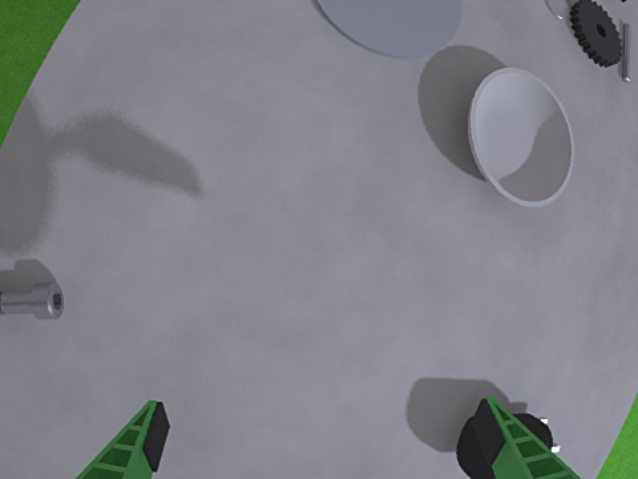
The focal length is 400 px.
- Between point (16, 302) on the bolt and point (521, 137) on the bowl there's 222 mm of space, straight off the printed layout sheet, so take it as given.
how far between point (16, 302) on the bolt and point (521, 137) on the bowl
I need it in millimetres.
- 222 mm
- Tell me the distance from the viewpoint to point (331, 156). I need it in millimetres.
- 150 mm
